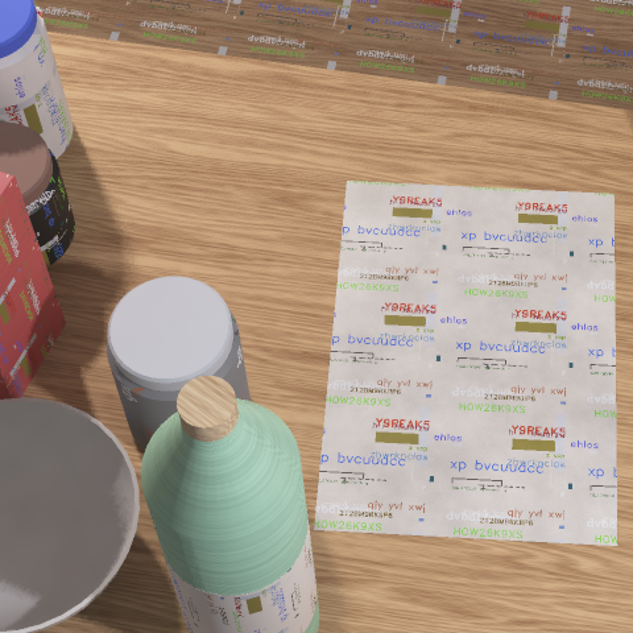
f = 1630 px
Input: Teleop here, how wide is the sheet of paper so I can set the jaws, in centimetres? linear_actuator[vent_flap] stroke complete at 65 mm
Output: Approx. 20.9 centimeters.
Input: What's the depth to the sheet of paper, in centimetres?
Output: Approx. 119.5 centimeters.
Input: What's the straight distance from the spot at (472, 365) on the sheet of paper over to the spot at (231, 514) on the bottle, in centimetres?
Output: Approx. 36.6 centimeters.
